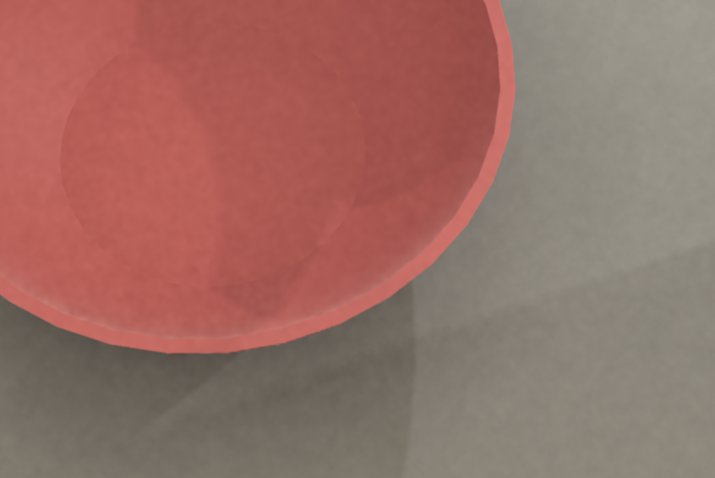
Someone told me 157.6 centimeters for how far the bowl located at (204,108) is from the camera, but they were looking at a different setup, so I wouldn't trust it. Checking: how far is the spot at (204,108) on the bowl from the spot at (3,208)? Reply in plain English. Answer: Somewhere around 5.3 centimeters.
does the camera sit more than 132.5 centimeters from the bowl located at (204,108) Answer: No
